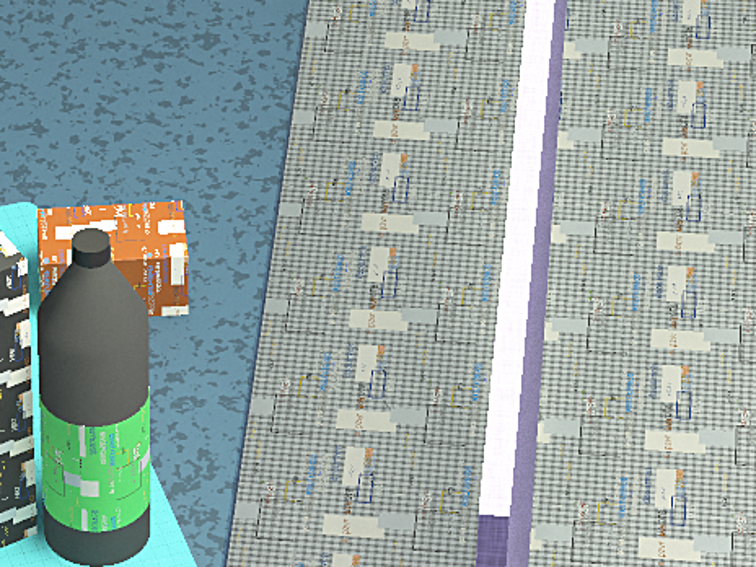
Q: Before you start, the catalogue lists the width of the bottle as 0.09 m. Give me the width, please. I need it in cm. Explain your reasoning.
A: Actual size = 9.0 cm (as stated)
No estimate is needed, so the answer is 9.0 cm.
